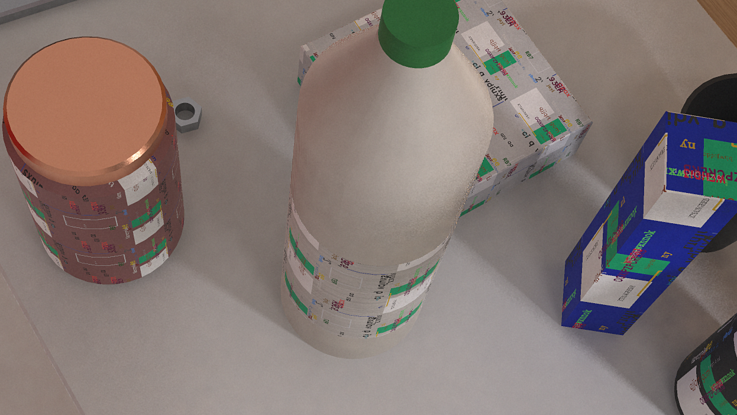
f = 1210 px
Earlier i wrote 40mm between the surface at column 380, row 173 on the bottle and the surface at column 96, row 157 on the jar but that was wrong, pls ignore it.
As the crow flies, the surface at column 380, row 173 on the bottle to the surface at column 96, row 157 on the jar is 168mm.
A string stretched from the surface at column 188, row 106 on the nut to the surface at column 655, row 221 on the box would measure 325mm.
